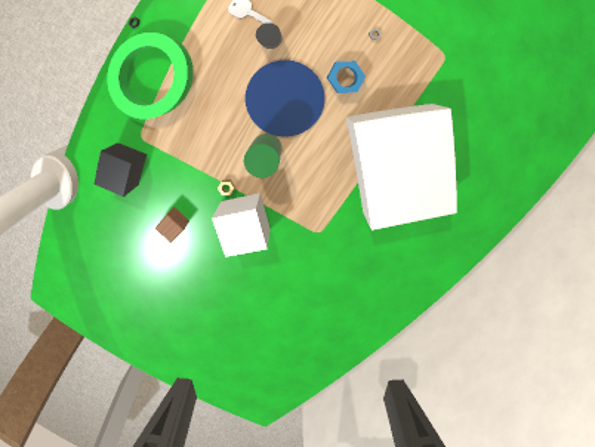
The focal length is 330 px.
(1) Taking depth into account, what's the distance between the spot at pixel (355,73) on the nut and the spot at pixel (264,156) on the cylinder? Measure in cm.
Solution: About 14.9 centimeters.
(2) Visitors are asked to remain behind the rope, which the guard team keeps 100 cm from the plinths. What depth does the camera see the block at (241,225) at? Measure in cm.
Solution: About 39.4 centimeters.
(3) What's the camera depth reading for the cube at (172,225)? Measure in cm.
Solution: About 42.1 centimeters.
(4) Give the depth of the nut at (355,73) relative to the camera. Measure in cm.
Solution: About 35.5 centimeters.
